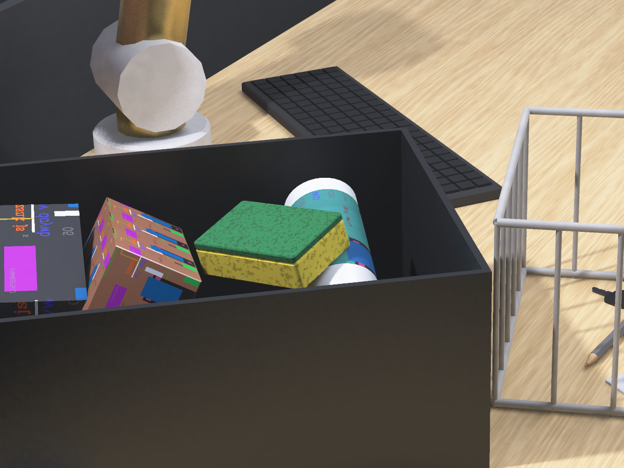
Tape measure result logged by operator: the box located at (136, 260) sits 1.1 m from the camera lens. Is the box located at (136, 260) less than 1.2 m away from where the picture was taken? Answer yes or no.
Yes.
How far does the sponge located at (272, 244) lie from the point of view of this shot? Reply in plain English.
The sponge located at (272, 244) has a depth from the camera of 1.2 m.
